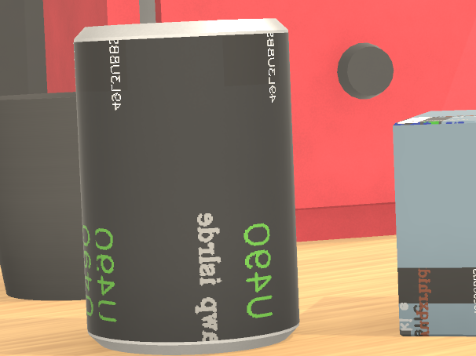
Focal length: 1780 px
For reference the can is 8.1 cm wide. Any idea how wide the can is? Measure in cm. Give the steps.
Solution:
Real span ≈ 8.1 cm (given)
Answer: 8.1 cm
